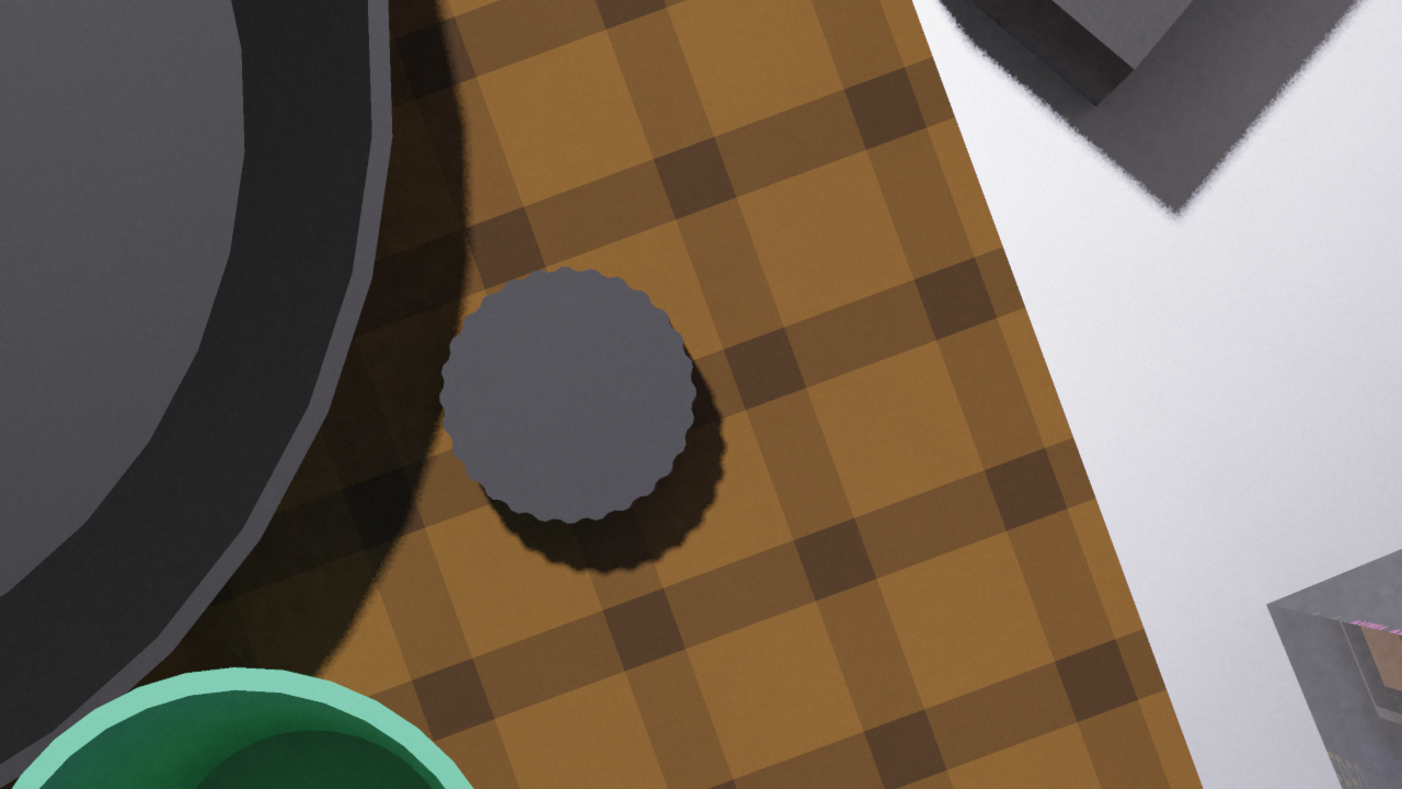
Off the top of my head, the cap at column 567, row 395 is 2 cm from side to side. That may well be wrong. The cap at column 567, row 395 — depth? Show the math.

True span ≈ 3.8 cm
Edges: (451, 439), (684, 351)
Apparent span = √((684 − 451)² + (439 − 351)²) = 249 px
Focal length ≈ 3670 px
Depth = focal length × true span / apparent span = 3670 × 3.8 / 249 = 56.0 cm
